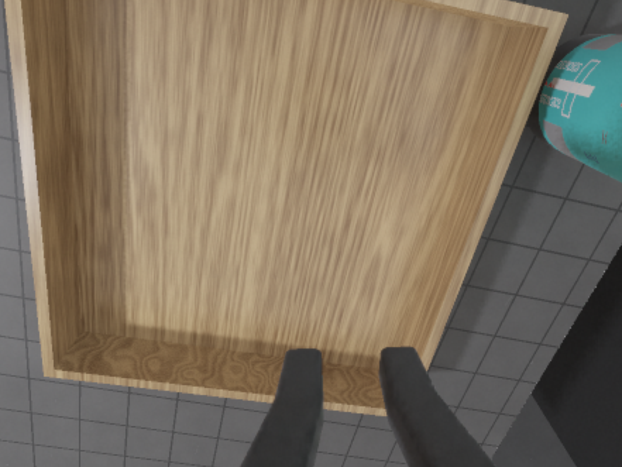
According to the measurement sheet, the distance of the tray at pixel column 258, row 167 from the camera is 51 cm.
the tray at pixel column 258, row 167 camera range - 51 cm
